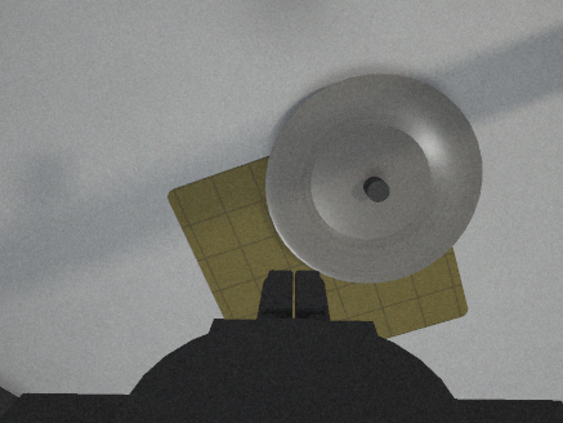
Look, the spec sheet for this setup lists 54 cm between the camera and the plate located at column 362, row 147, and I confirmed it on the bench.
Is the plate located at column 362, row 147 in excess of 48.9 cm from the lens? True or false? true
